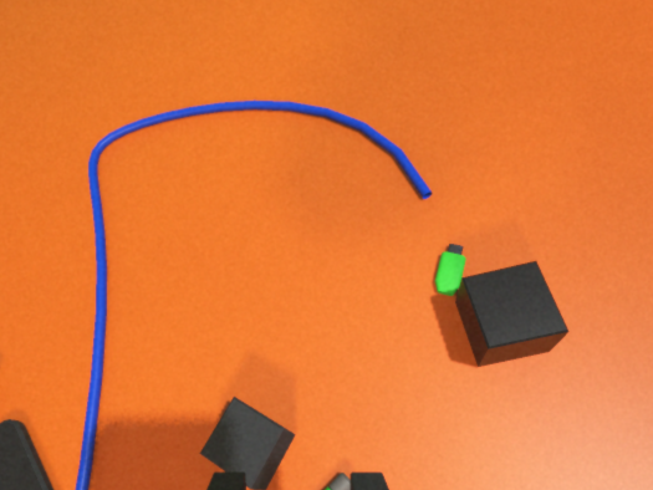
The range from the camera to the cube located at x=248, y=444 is 23.3 cm.
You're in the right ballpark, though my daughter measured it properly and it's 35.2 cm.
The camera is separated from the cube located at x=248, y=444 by 35.2 cm.
